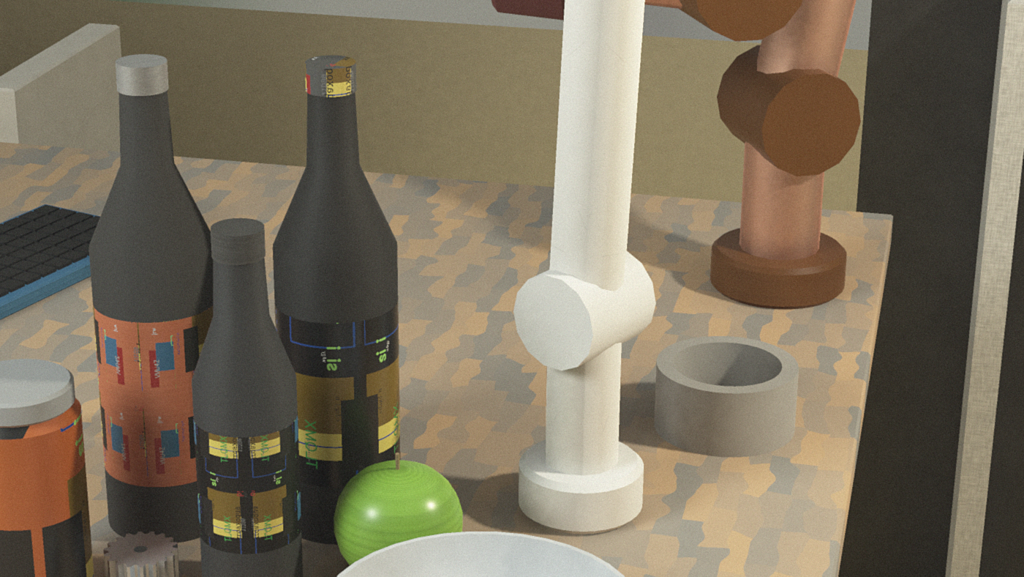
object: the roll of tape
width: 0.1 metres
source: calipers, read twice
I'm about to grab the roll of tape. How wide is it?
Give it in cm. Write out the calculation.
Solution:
Actual size ≈ 10.0 cm (given)
So the width is 10.0 cm.
